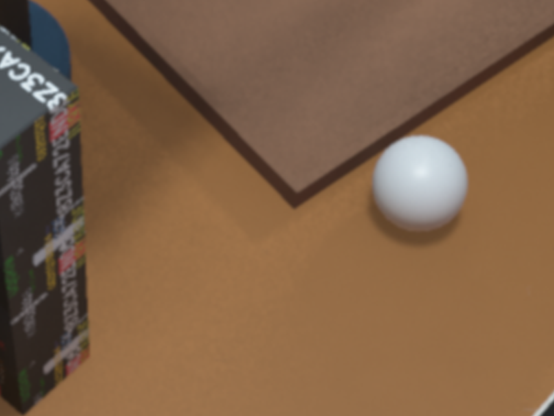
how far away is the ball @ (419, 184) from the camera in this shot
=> approximately 27 inches
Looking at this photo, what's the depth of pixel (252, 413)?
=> approximately 25.9 inches
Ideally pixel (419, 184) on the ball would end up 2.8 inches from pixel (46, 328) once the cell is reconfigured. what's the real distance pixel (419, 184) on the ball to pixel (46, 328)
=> approximately 7 inches
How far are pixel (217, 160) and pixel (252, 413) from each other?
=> approximately 5.2 inches
